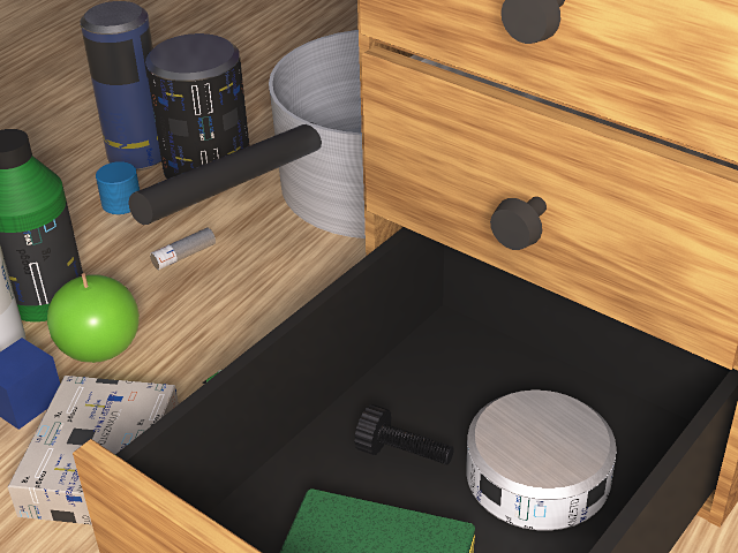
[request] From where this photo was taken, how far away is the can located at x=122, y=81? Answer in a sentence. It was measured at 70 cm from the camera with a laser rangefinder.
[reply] The range from the camera to the can located at x=122, y=81 is 70 cm.
